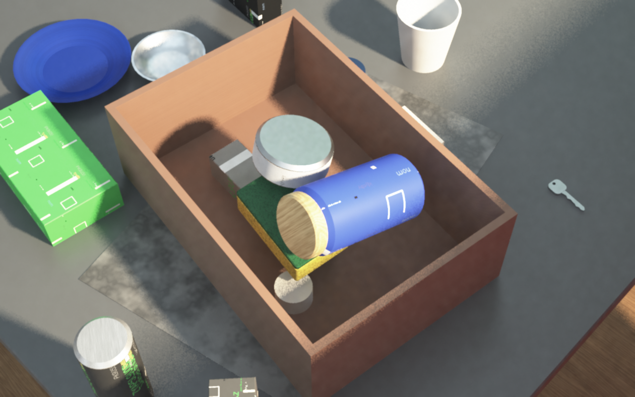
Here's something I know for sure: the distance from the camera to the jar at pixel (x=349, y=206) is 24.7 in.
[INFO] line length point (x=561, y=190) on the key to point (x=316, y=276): 8.9 in
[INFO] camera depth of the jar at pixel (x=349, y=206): 24.7 in
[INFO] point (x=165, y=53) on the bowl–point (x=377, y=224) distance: 13 in
